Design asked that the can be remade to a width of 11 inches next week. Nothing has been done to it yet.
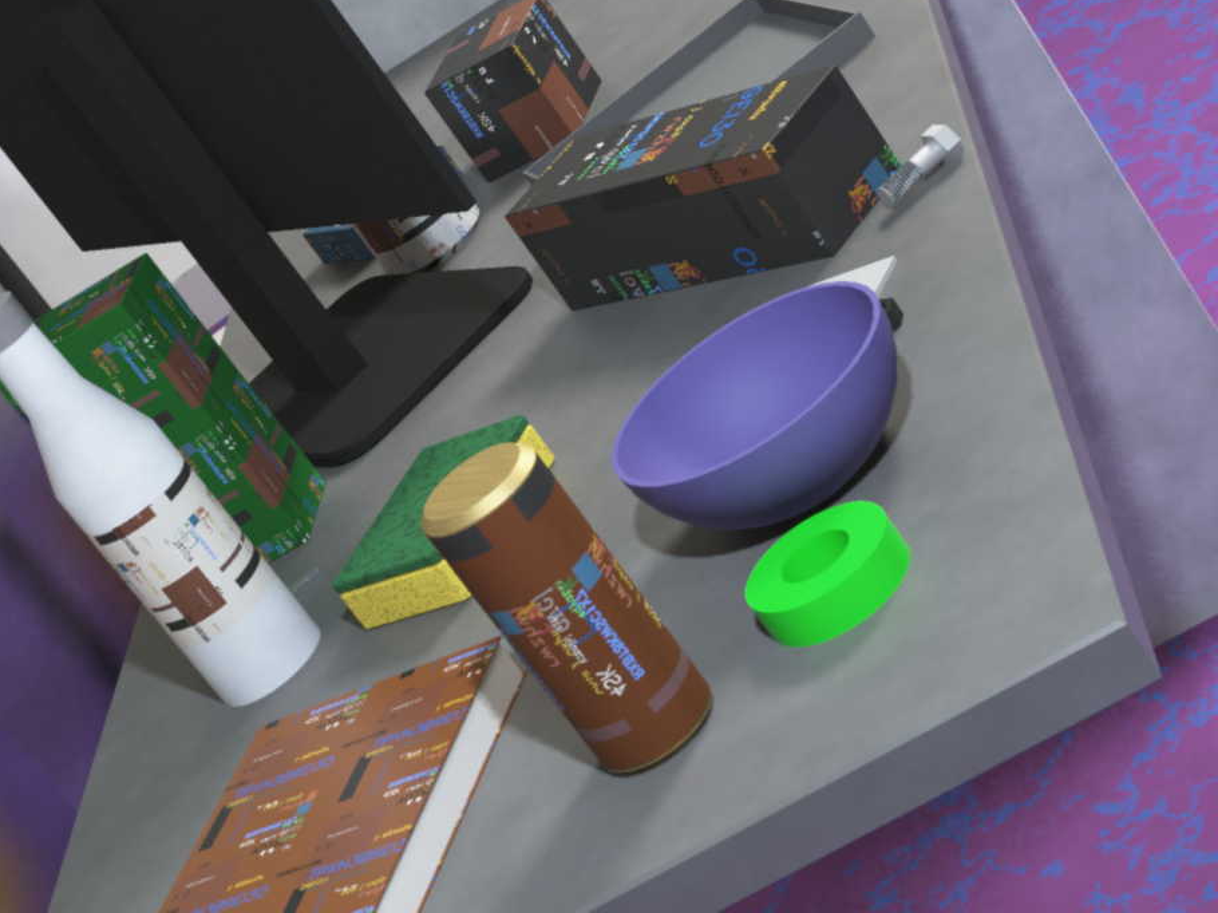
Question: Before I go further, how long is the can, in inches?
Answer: 6 inches.

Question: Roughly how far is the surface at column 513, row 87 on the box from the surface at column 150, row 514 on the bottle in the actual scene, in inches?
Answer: 22 inches.

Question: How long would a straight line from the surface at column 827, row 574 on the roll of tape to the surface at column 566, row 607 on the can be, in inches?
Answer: 4 inches.

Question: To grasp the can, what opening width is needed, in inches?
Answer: 2 inches.

